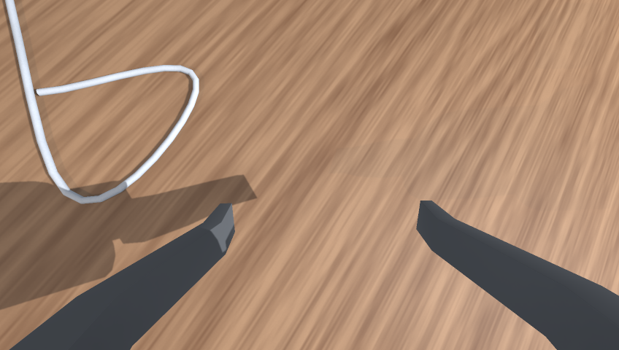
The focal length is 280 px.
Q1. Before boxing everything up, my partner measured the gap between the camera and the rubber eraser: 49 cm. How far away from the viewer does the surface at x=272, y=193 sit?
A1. 19.7 cm

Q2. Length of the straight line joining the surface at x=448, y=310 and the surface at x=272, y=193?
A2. 15.6 cm

